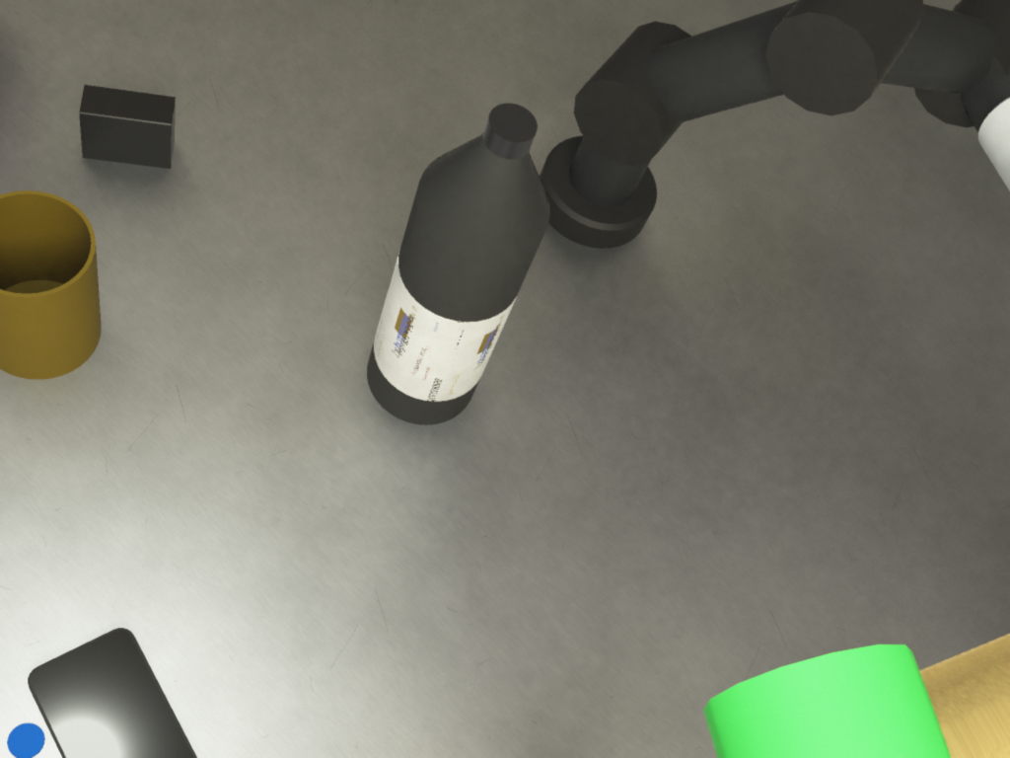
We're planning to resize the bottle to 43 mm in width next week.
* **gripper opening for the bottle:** 84 mm
